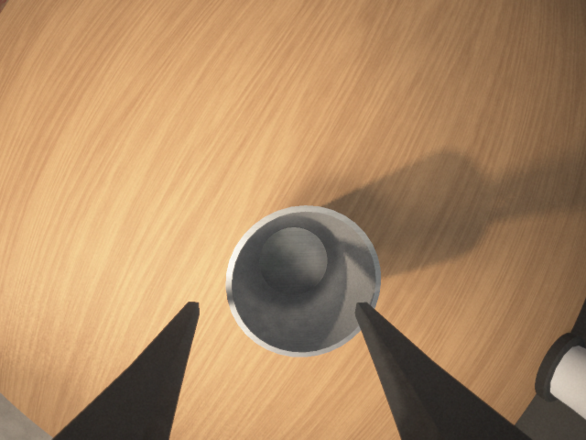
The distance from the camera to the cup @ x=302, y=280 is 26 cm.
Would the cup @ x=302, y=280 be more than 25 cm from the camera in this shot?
Yep.
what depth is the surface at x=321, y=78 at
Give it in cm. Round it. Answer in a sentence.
That's 26 cm.
